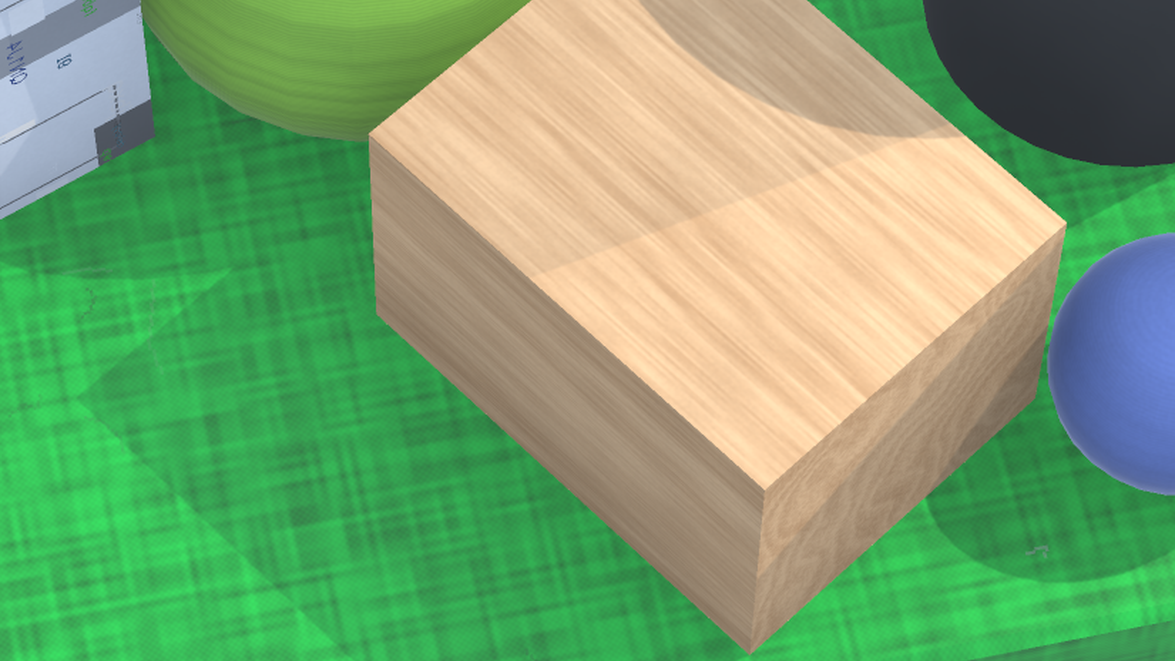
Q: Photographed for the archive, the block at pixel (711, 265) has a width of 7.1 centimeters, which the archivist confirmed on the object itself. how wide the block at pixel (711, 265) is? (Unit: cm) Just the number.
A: 7.1
